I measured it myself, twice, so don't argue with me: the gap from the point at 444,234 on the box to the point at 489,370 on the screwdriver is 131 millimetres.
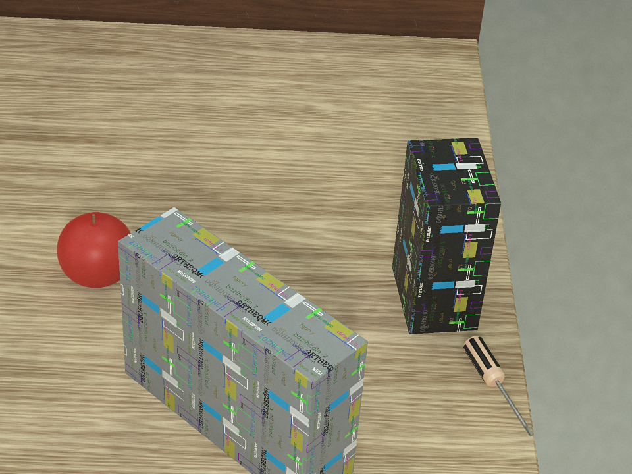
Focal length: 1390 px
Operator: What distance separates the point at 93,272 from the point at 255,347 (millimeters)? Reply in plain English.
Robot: As the crow flies, the point at 93,272 to the point at 255,347 is 273 millimetres.
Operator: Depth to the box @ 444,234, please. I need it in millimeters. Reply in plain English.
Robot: The depth of the box @ 444,234 is 1214 millimetres.
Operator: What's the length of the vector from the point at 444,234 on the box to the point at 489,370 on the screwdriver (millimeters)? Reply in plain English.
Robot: The vector from the point at 444,234 on the box to the point at 489,370 on the screwdriver has a length of 131 millimetres.
